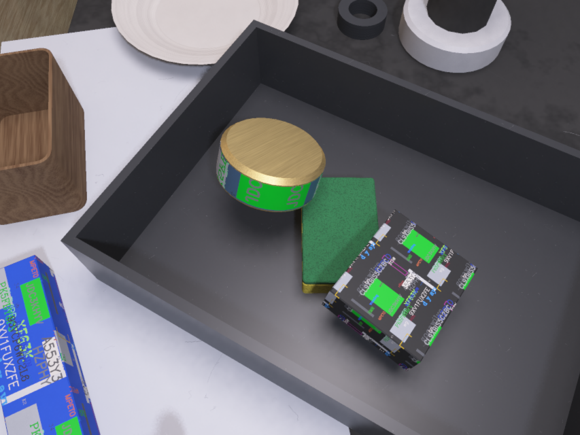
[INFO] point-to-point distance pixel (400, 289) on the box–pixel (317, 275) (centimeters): 6.7
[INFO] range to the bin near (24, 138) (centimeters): 47.9
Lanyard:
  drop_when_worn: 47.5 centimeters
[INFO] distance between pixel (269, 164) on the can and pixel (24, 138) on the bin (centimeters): 26.9
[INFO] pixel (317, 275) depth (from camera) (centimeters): 38.1
